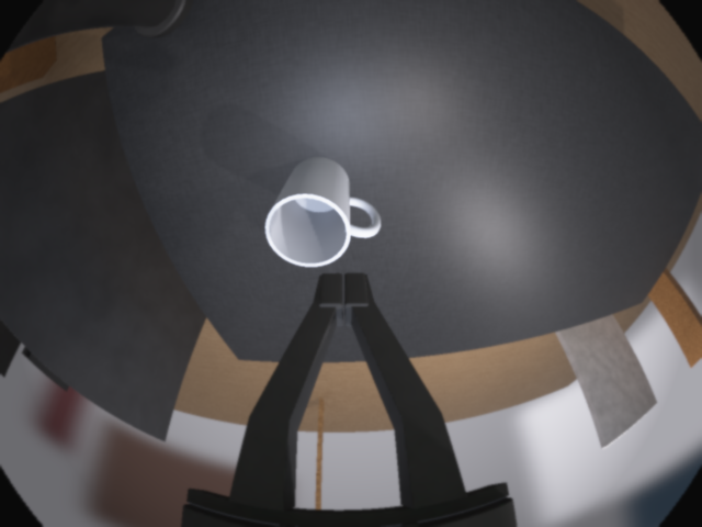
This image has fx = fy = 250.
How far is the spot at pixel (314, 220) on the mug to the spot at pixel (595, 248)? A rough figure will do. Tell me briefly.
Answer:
roughly 0.61 metres
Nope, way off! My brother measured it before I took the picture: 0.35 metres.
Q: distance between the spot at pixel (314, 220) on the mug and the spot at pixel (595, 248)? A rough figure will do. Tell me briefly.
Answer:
Straight line: 0.35 metres.
